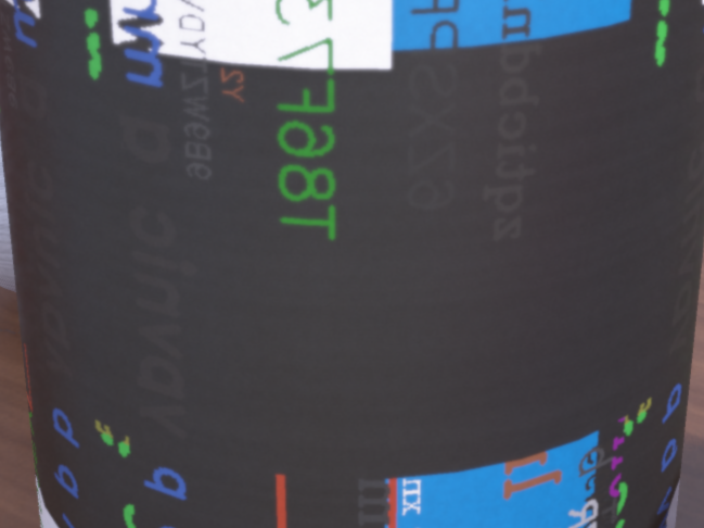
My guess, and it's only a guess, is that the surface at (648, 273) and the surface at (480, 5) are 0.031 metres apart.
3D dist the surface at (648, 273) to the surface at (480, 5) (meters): 0.035
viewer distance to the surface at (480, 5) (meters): 0.123
